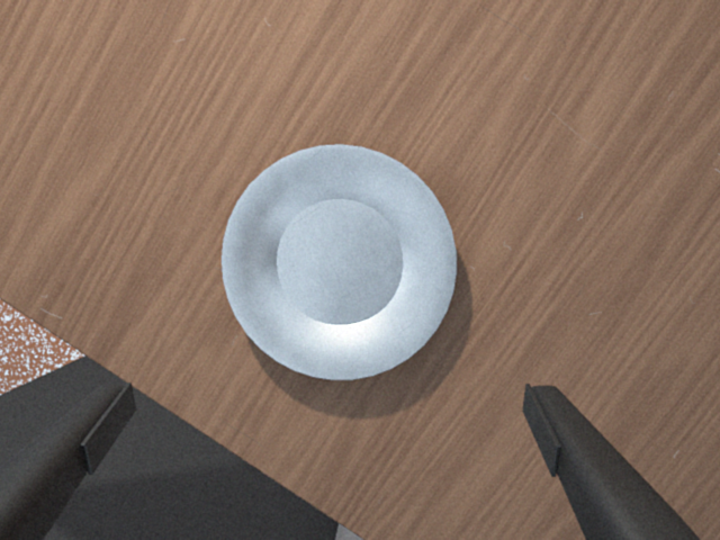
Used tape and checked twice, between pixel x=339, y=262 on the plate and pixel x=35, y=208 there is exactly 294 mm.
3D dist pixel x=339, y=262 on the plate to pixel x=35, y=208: 294 mm
